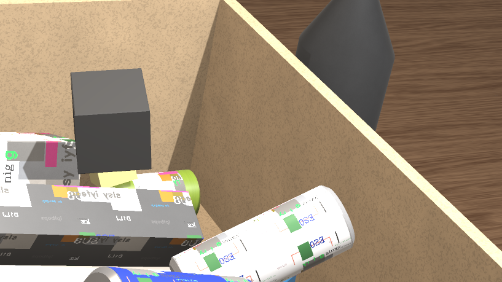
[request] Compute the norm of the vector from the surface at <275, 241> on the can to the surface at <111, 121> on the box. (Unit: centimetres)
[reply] Roughly 17.6 cm.
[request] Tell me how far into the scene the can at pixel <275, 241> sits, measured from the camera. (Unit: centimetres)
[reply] Roughly 91 cm.
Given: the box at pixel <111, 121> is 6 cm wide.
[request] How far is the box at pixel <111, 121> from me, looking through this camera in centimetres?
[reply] Roughly 98.6 cm.
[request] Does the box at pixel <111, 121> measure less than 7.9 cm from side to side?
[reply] Yes.
